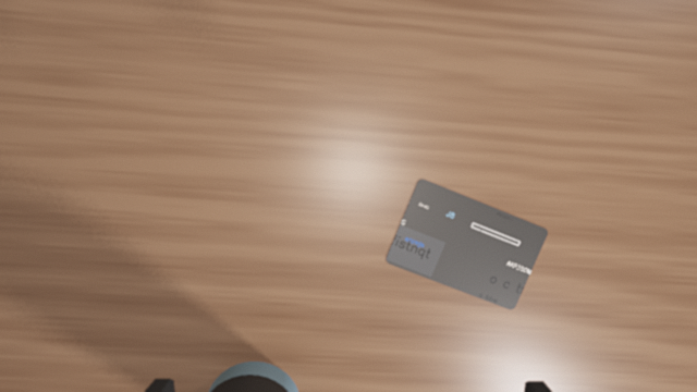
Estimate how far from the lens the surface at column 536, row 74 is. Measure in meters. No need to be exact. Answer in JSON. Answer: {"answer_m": 0.24}
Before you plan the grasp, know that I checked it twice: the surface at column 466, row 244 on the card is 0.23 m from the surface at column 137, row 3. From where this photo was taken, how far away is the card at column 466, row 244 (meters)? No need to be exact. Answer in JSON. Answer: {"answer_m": 0.25}
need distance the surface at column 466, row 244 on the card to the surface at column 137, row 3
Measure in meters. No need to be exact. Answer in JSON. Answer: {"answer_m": 0.23}
